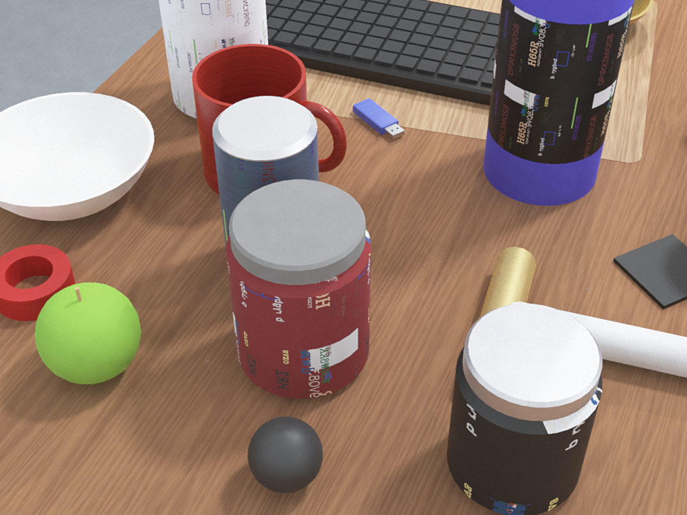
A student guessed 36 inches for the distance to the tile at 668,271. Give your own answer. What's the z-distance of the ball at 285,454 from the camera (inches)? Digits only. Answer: 22
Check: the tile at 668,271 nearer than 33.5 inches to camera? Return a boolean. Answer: True
